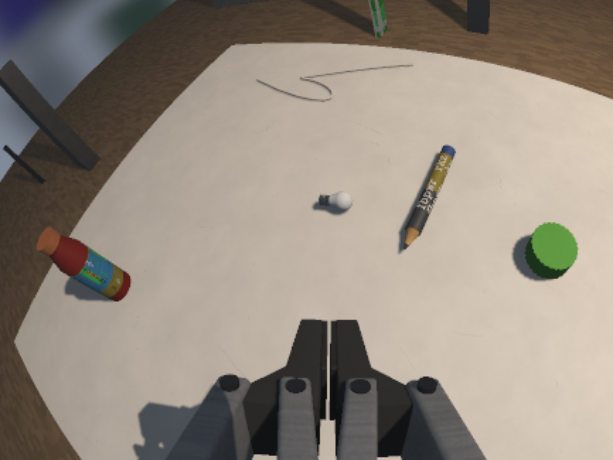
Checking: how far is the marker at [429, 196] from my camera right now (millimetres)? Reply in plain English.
The camera is separated from the marker at [429, 196] by 320 mm.
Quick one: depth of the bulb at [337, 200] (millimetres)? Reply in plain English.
The bulb at [337, 200] is at a depth of 346 mm.
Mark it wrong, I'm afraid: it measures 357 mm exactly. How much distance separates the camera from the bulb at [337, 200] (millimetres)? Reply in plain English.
The camera is separated from the bulb at [337, 200] by 357 mm.
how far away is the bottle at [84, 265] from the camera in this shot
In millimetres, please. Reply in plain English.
The distance between the lens and the bottle at [84, 265] is 342 mm.
